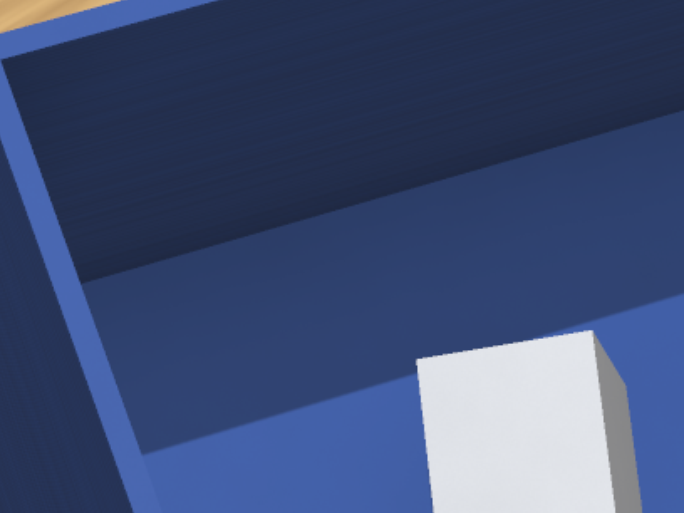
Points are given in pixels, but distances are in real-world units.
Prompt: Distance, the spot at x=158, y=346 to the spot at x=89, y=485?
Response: 21.2 cm

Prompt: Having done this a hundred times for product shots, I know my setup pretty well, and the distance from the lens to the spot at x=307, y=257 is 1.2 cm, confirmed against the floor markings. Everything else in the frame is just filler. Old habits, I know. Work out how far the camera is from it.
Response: Roughly 133.4 cm. The 1.2 cm figure must have the wrong number or unit.

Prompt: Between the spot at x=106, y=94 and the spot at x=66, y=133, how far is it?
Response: 2.4 cm

